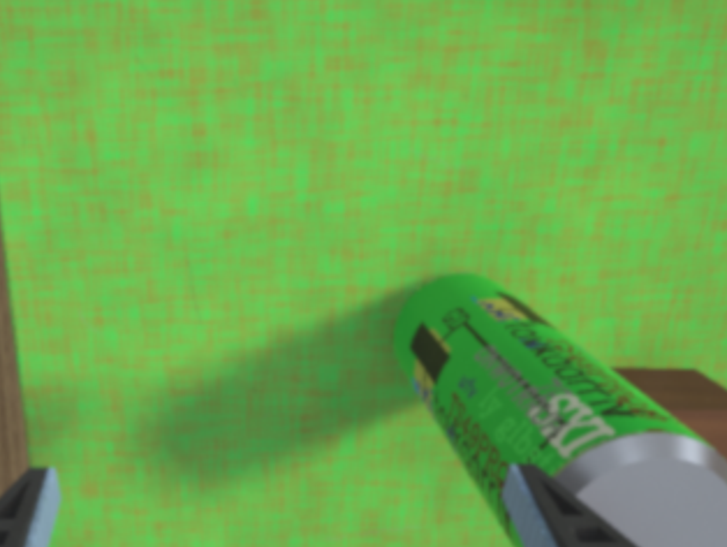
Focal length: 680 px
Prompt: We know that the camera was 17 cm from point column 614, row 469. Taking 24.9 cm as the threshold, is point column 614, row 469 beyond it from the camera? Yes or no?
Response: no

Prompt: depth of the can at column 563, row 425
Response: 18.3 cm

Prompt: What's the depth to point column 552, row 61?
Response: 27.8 cm

